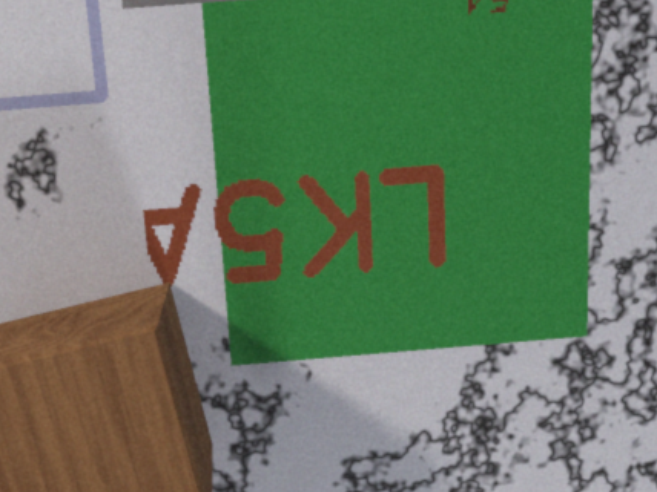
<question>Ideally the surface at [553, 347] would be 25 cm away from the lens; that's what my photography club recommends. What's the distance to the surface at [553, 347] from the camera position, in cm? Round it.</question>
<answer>Approximately 22 cm.</answer>
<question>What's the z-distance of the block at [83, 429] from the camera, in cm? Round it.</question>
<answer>Approximately 16 cm.</answer>
